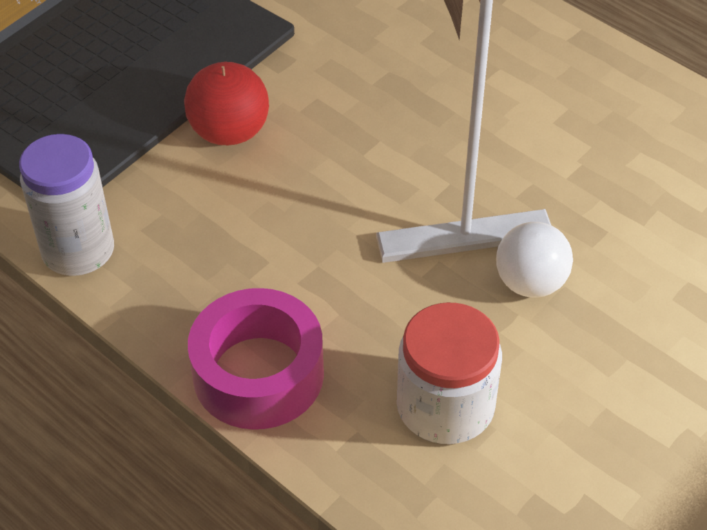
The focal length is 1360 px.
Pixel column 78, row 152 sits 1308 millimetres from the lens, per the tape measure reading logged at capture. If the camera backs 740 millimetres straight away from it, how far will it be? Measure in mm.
That would be 2048 millimetres.
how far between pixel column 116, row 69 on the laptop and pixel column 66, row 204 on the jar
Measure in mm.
I get 313 millimetres.
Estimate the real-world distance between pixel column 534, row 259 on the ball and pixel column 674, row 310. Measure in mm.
I get 160 millimetres.
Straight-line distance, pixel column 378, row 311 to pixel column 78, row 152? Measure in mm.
331 millimetres
